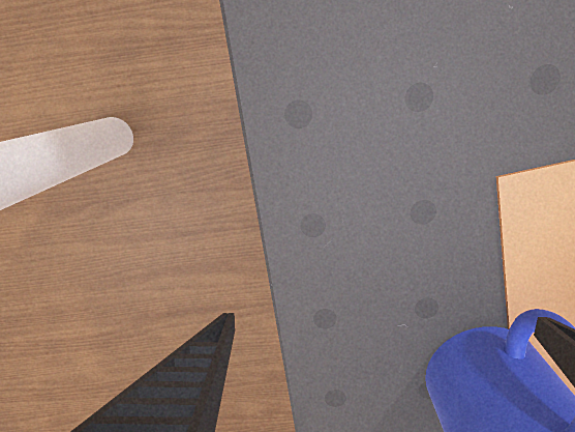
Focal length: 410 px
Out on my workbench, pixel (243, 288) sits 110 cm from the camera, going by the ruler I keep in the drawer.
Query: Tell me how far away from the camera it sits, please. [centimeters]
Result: 110 cm.
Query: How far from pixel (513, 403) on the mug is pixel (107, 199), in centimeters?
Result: 101.9 cm.
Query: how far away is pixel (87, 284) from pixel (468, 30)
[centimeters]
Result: 114.7 cm.
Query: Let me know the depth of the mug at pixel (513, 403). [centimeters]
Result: 18.5 cm.
